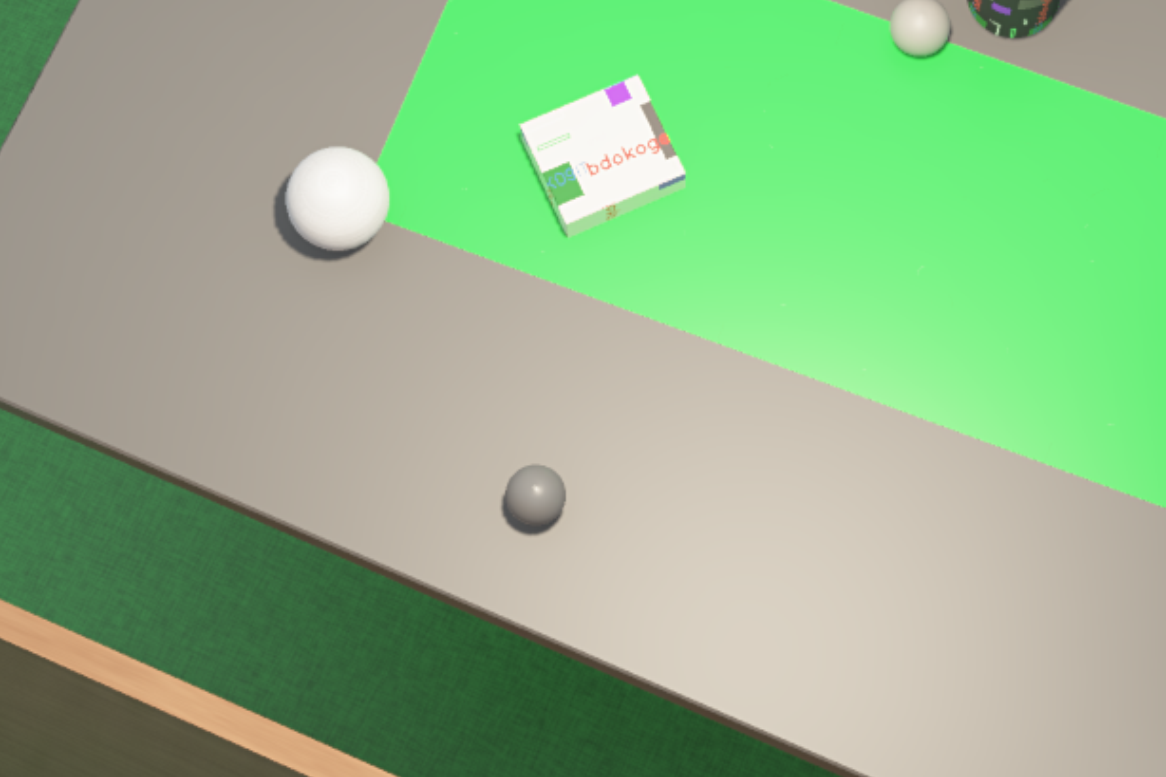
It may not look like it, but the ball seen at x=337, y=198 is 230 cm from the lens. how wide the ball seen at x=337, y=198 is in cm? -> 6 cm wide.
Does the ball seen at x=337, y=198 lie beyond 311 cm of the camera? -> Nope
